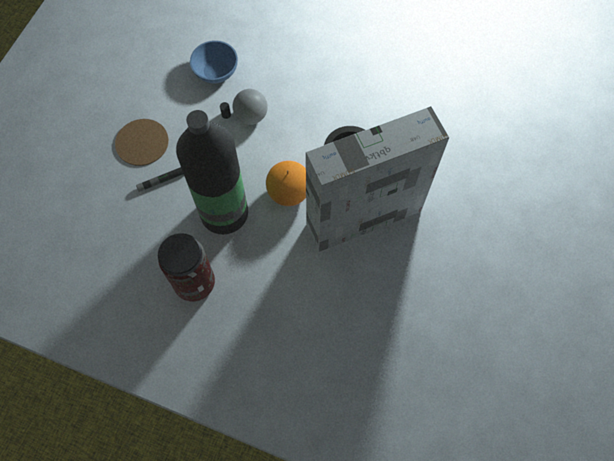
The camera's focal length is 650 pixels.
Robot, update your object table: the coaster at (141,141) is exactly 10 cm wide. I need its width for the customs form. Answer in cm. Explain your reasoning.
Actual size: about 10.0 cm (from the question)
Answer: 10.0 cm
